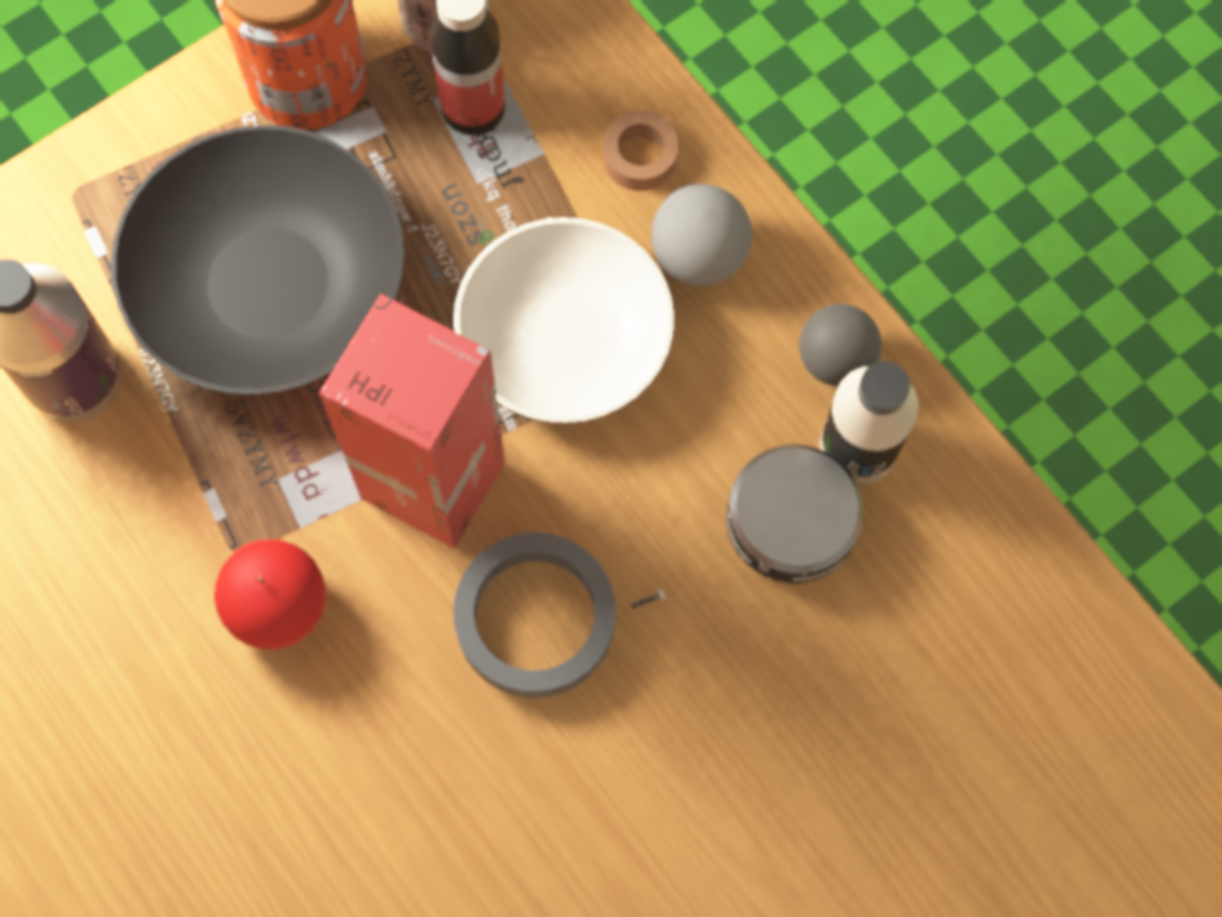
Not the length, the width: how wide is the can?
3.3 in.
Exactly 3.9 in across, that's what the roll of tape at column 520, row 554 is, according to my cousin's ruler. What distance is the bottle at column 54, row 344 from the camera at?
45 in.
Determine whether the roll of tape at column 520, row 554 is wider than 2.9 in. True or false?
True.
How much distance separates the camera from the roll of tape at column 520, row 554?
47.4 in.
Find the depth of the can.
47.2 in.
